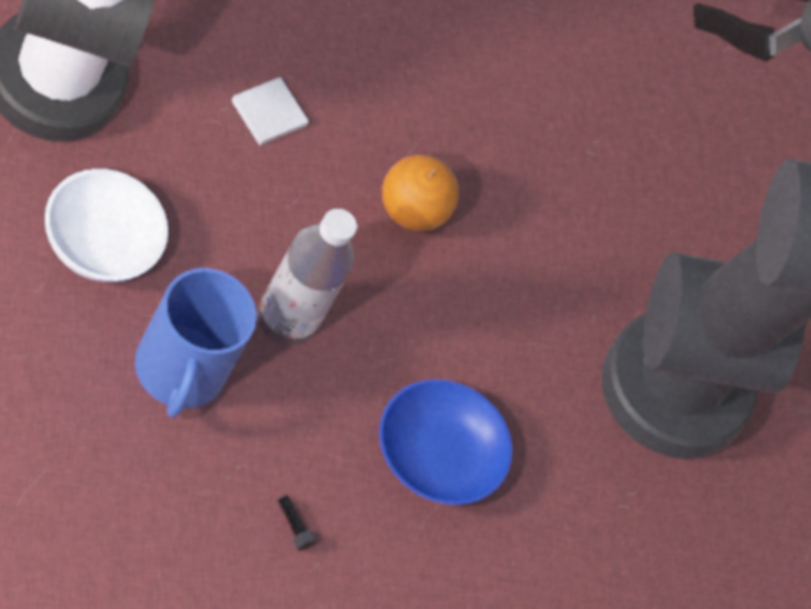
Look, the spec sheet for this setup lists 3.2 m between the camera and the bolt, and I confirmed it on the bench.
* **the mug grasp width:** 0.06 m
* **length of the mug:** 0.1 m
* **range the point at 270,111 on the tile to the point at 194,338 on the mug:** 0.2 m
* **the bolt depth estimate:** 3.2 m
